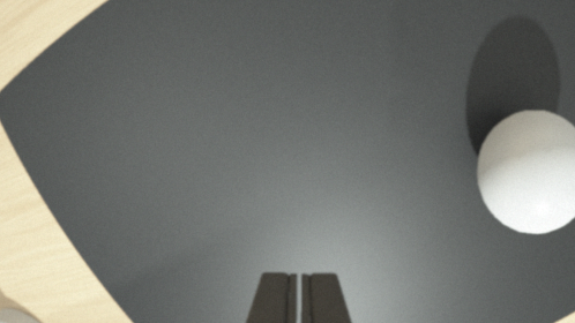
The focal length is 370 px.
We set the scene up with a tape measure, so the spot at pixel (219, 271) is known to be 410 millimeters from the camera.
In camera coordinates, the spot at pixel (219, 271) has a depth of 410 millimeters.
